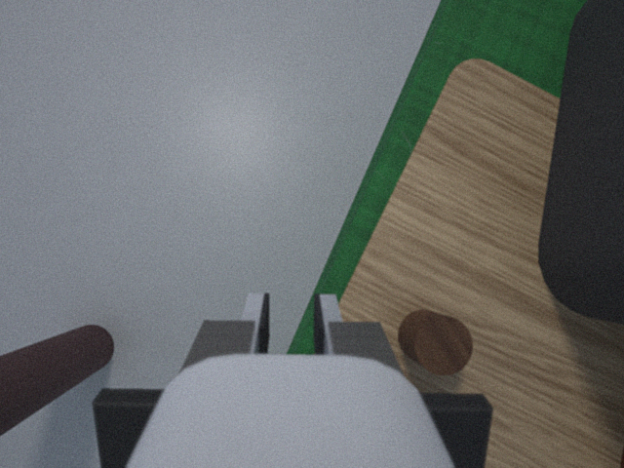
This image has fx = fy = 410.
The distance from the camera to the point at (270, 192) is 830 mm.
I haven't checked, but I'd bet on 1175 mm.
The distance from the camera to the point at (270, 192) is 830 mm.
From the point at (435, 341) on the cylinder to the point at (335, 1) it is 887 mm.
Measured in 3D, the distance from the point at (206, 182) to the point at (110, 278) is 264 mm.
